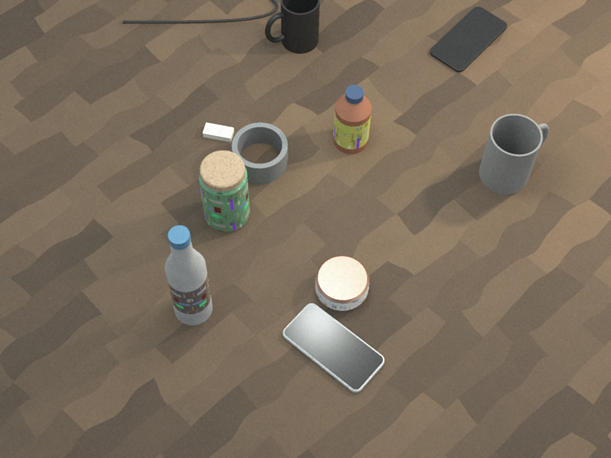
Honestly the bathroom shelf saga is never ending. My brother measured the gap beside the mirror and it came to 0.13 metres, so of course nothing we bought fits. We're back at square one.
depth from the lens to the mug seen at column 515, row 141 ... 1.69 metres
